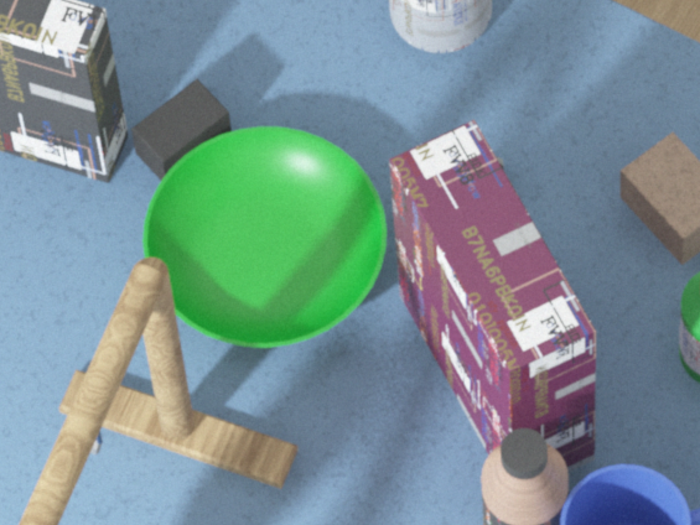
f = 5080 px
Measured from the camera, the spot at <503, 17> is 3.52 metres away.
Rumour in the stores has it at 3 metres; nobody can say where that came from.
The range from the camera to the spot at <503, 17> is 3.52 metres.
